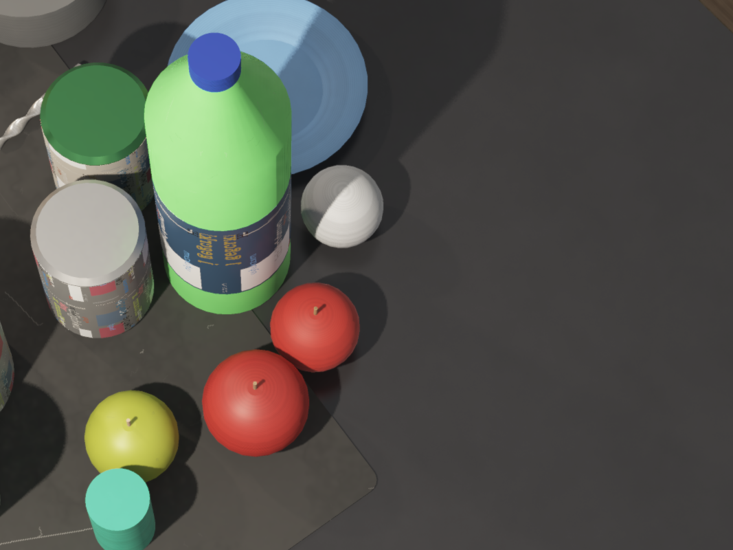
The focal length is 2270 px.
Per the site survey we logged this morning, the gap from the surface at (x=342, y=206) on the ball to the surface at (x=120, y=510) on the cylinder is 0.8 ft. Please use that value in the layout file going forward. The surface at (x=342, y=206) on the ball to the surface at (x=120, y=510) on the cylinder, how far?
0.8 ft
